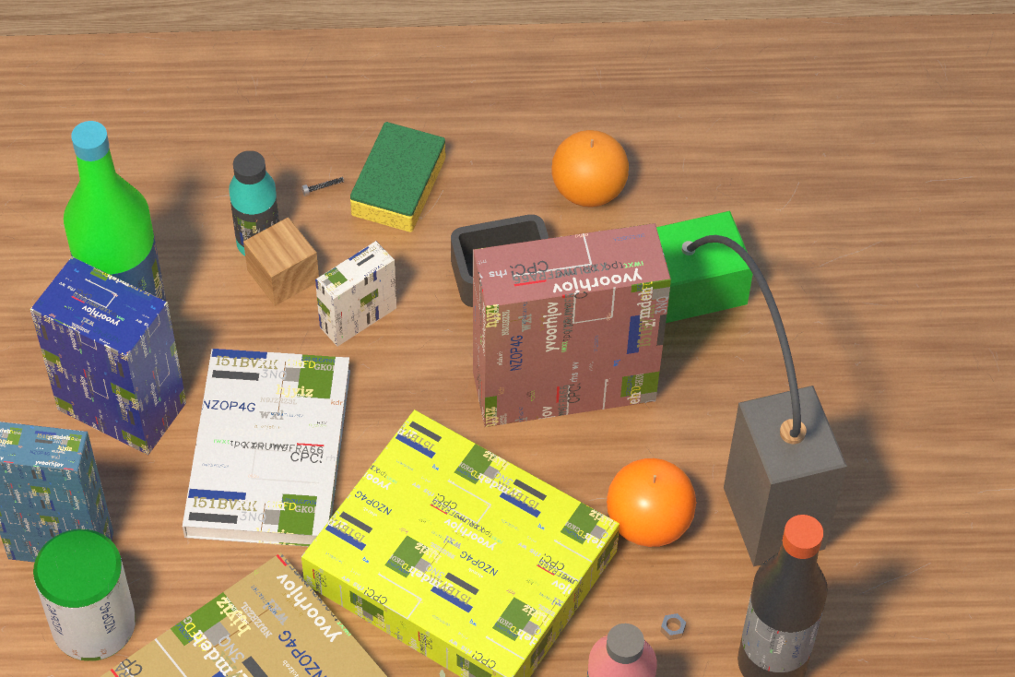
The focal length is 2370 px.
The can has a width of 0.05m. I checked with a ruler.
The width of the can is 0.05m.
